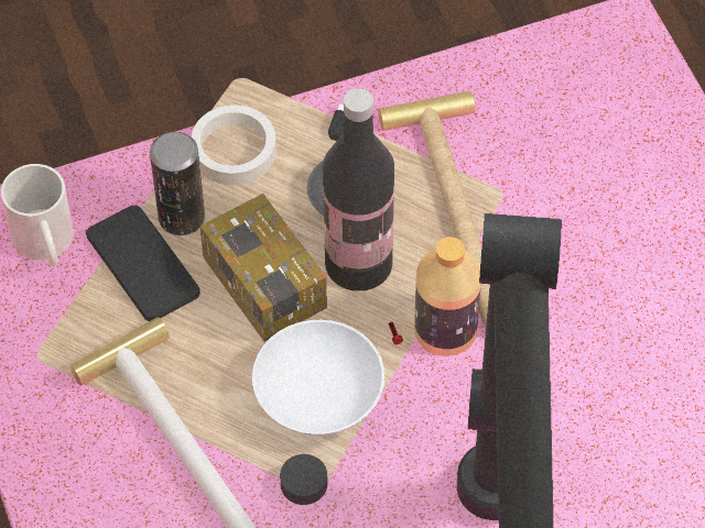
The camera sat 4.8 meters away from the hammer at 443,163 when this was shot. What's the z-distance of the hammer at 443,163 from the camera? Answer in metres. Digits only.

4.8

